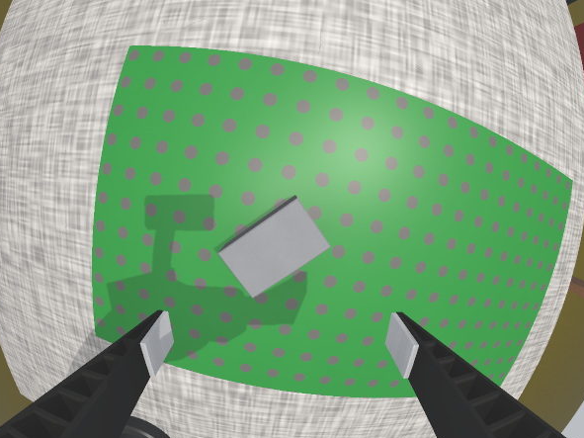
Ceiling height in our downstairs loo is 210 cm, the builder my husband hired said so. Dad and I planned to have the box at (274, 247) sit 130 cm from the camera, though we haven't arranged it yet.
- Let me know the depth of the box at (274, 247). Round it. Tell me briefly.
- I'd estimate 18 cm.
